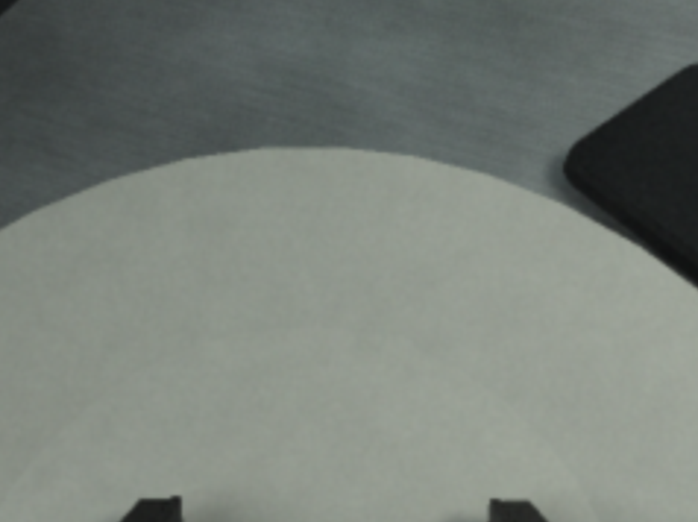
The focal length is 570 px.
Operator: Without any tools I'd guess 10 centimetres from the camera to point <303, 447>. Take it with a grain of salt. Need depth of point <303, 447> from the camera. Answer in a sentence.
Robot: The depth is 13.5 centimetres.
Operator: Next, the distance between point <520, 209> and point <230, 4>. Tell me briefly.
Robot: approx 15.2 centimetres
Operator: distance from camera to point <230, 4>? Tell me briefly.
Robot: Estimated at 24.5 centimetres.
